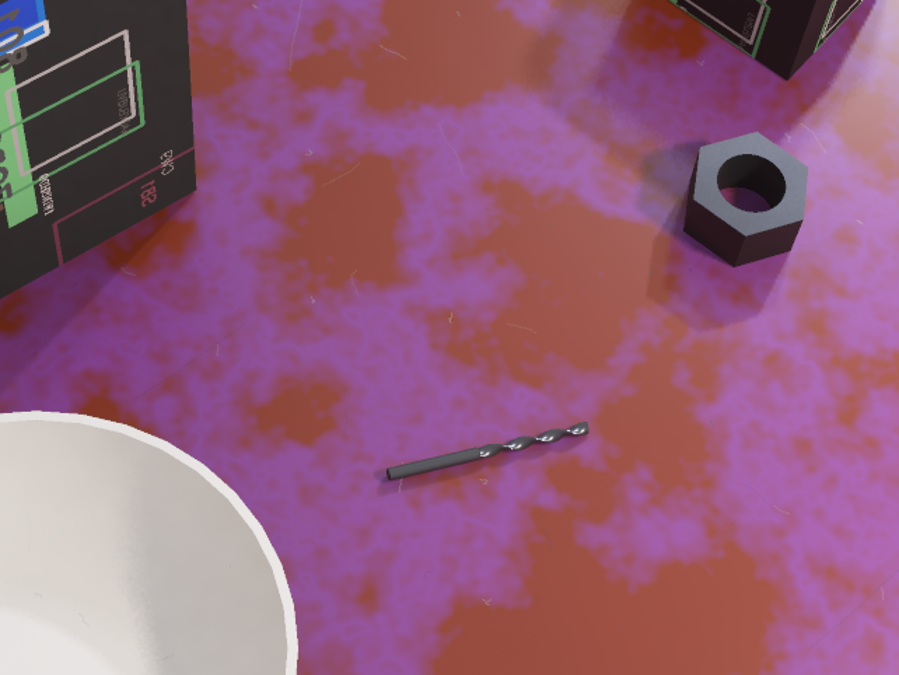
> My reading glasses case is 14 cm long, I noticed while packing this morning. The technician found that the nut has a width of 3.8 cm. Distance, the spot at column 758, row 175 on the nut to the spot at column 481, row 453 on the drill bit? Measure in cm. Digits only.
13.8
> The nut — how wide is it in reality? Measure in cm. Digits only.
3.8
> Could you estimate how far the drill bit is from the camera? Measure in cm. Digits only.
62.9
